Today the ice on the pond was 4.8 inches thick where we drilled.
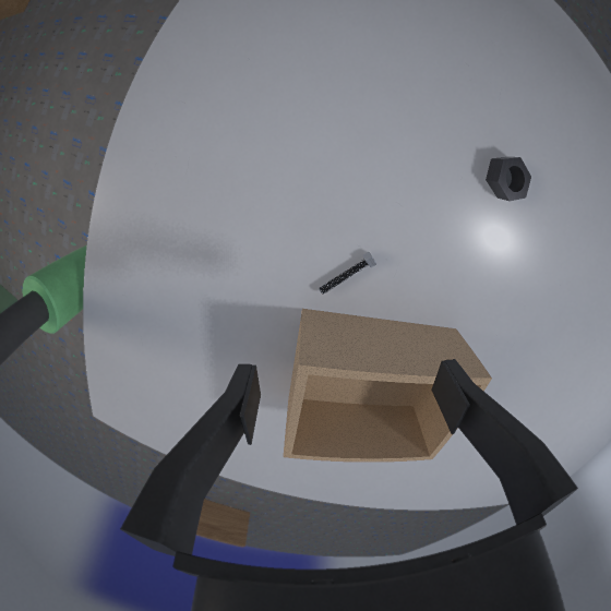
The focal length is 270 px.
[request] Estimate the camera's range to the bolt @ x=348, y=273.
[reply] Estimated at 9.1 inches.
